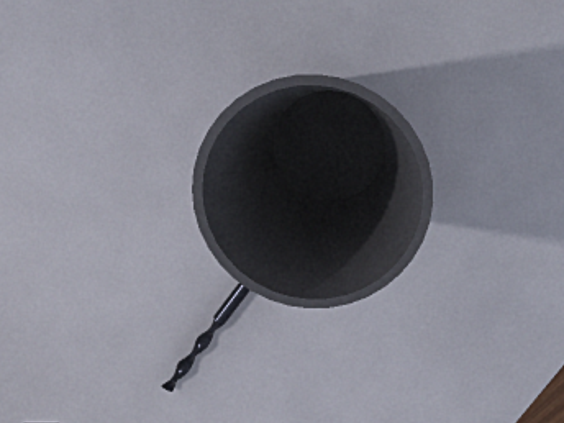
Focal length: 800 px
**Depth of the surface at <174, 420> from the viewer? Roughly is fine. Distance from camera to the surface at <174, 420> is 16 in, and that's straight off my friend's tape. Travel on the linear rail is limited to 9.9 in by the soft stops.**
It's 16 in away.

